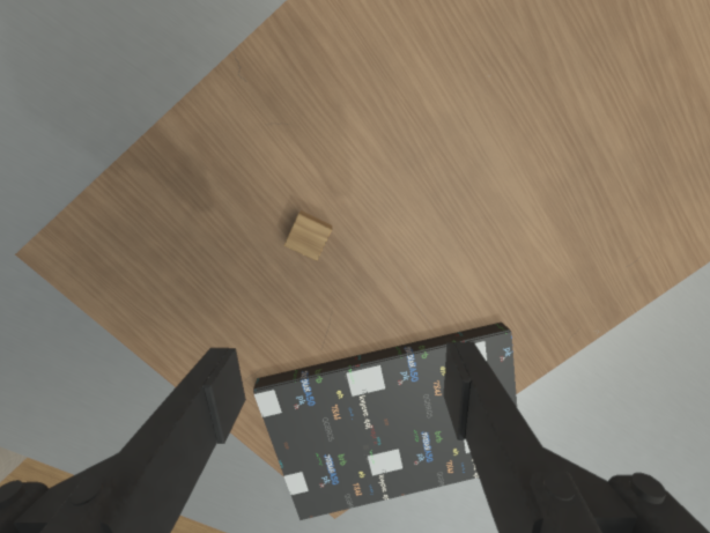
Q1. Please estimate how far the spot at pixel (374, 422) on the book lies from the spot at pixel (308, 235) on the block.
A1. I get 13.8 cm.

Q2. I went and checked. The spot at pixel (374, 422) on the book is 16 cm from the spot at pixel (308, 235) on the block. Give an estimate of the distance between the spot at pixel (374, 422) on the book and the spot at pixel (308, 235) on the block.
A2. I get 16 cm.

